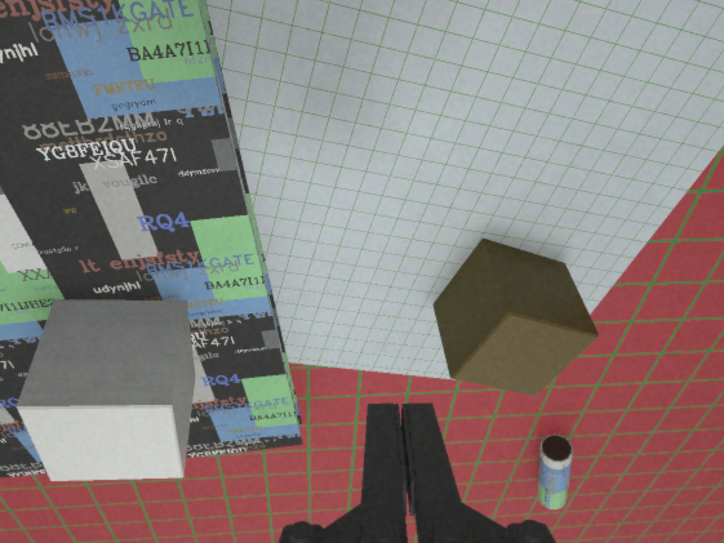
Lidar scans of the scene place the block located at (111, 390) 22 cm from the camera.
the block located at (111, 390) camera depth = 22 cm.
